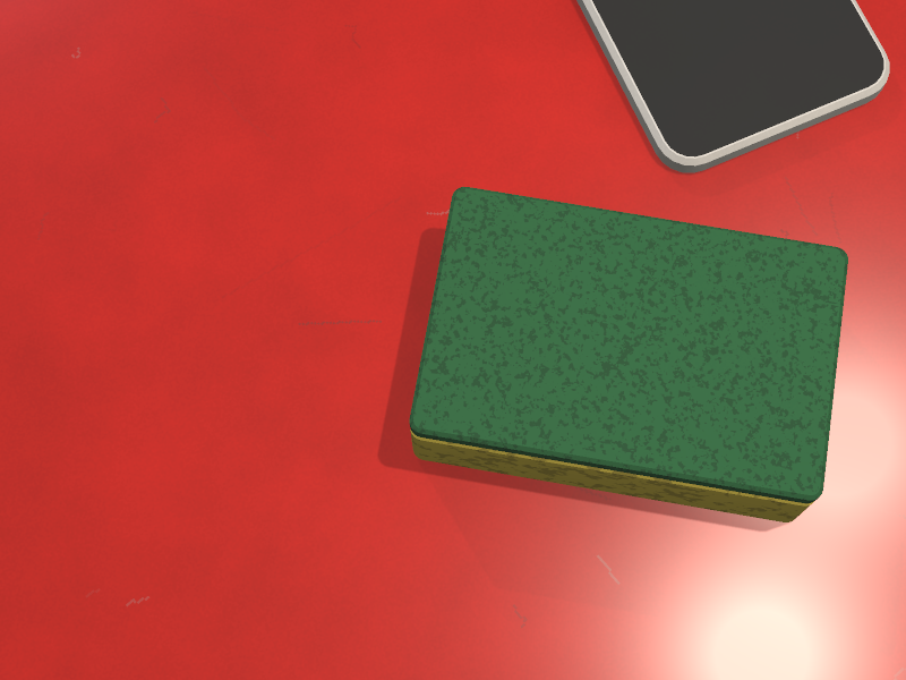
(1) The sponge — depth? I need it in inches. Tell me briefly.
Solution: Depth: 15 inches.
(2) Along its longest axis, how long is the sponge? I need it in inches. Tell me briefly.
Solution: Probably 4 inches.
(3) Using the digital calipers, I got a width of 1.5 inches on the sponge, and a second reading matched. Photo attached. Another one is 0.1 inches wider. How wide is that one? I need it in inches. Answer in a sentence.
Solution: It works out to 1.6 inches.
